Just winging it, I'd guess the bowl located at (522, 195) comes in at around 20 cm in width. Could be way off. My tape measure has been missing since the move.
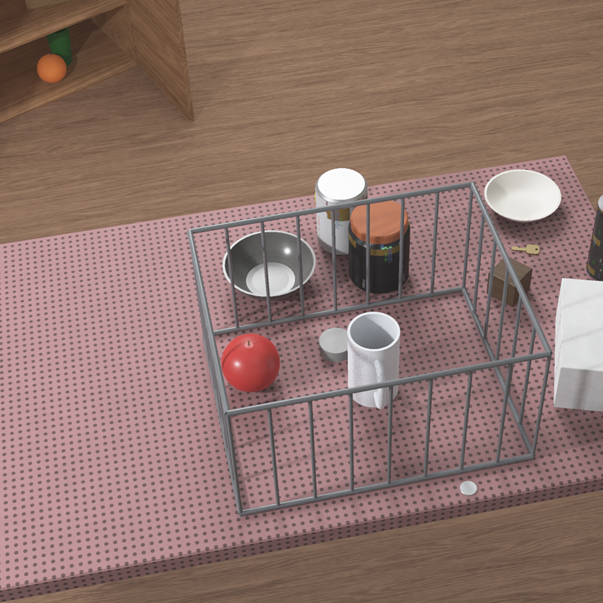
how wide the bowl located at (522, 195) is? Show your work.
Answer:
Distance ~ 184.4 cm
Endpoints: (484, 192), (560, 199)
Apparent size = sqrt((560 - 484)**2 + (199 - 192)**2) = 76 px
Focal length ~ 1230 px
Real size = distance * apparent size / focal length = 184.4 * 76 / 1230 = 11.4 cm
